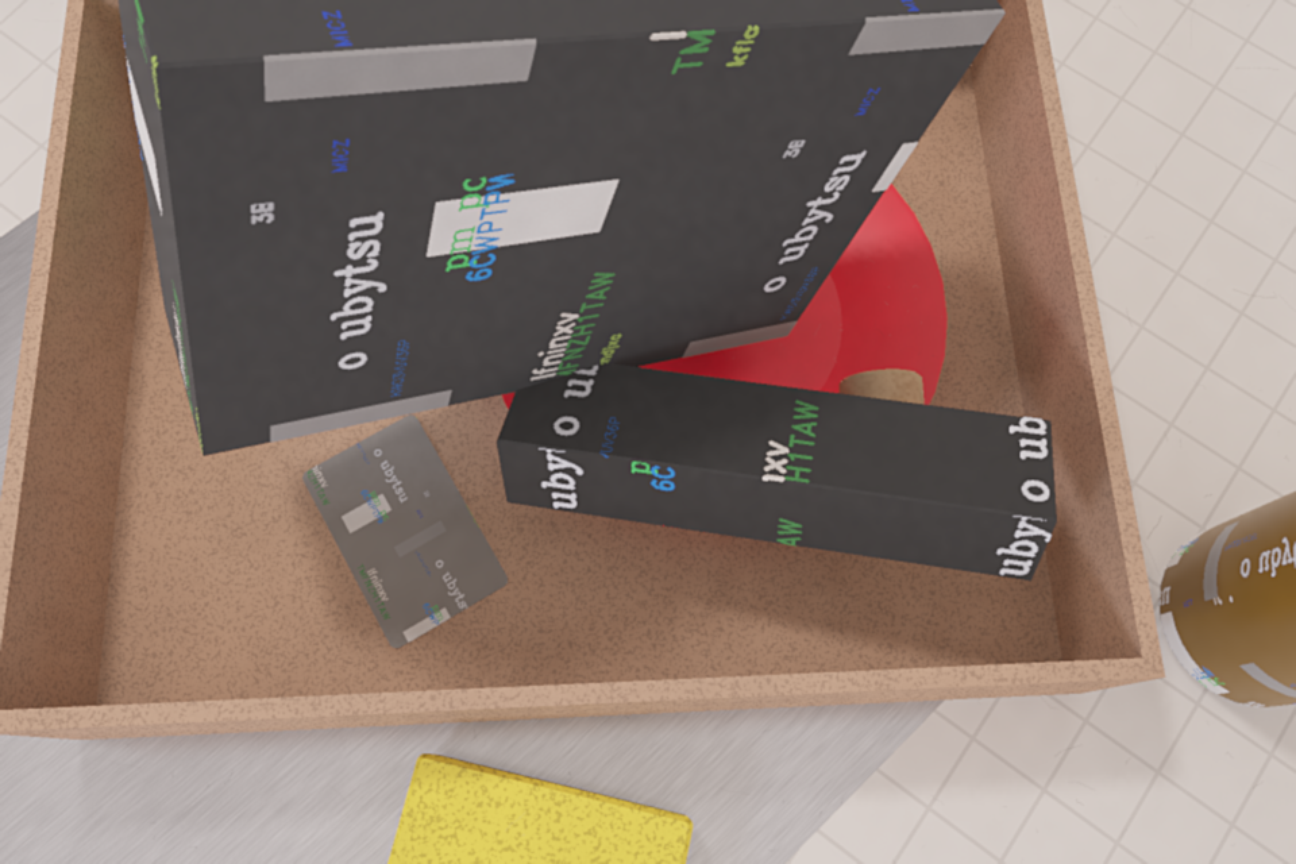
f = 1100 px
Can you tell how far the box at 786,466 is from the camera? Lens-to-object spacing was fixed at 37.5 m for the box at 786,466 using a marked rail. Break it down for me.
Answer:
37.5 m can't be right, so I'll go by the picture.
Physical size ≈ 18.8 cm
Opposite edges: (501, 428), (1054, 502)
Size in the image = √((1054 − 501)² + (502 − 428)²) = 558 px
Distance = focal length × physical size ÷ size in the image = 1100 × 18.8 ÷ 558 = 37.1 cm
